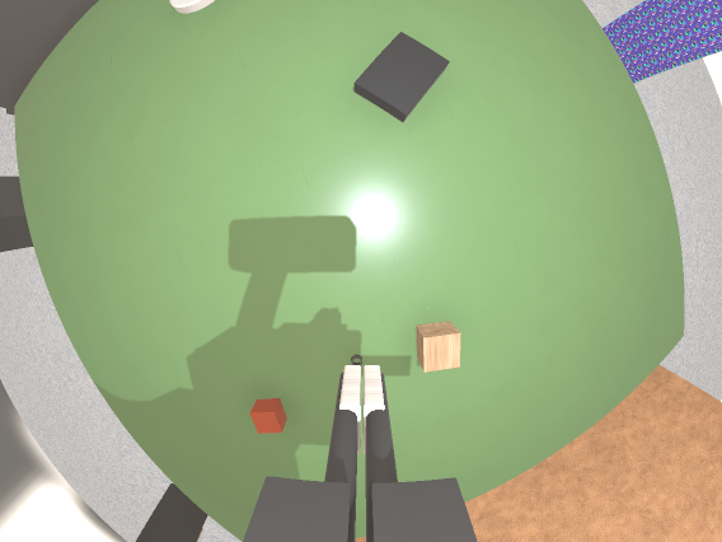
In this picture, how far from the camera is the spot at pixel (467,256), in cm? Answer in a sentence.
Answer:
The z-distance from the camera to the spot at pixel (467,256) is 31.7 cm.
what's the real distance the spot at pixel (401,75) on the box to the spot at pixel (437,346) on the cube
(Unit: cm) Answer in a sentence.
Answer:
The distance from the spot at pixel (401,75) on the box to the spot at pixel (437,346) on the cube is 28.8 cm.
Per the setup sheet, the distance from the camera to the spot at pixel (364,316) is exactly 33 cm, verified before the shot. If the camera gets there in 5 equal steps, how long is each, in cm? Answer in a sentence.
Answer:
Going by the figure you gave, it's 6.6 cm.
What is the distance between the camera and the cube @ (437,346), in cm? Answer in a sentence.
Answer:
The cube @ (437,346) is at a depth of 29.4 cm.
